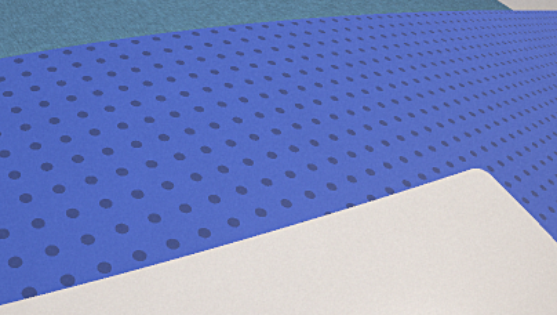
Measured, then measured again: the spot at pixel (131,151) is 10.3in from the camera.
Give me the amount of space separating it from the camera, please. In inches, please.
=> 10.3in
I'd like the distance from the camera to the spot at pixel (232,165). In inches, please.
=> 10.8in
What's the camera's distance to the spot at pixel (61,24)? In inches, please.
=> 64in
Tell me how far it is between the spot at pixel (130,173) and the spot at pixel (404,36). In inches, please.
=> 12.8in
